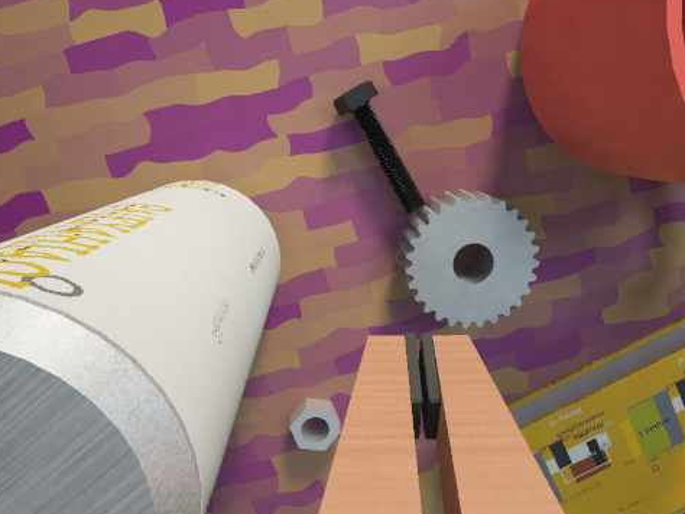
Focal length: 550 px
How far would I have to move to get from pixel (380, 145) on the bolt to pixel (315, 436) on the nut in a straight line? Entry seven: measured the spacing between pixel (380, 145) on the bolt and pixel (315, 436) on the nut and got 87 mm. 87 mm.
